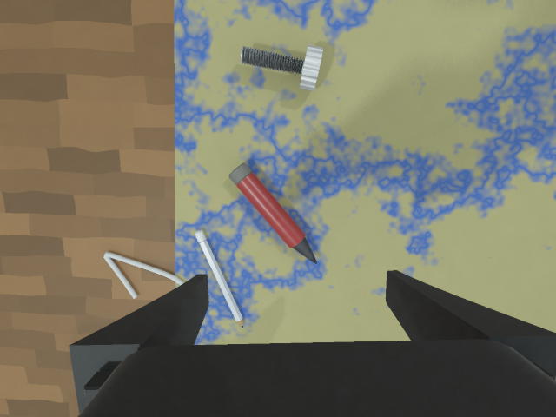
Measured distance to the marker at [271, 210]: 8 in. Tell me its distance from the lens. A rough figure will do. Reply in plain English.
Relative to the camera, the marker at [271, 210] sits at a depth of 8 in.
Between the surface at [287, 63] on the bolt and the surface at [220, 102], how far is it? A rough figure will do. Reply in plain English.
Going straight from the surface at [287, 63] on the bolt to the surface at [220, 102] covers 2 in.
